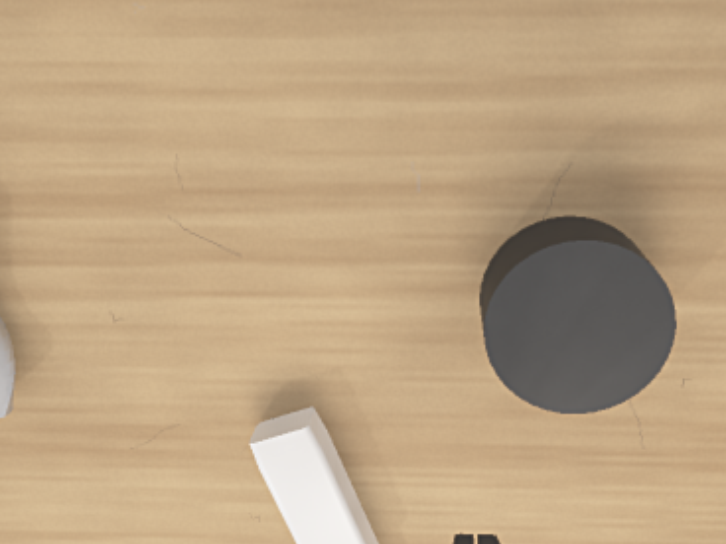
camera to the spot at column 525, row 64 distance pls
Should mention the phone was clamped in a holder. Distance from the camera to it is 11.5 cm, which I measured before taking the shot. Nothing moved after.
11.5 cm
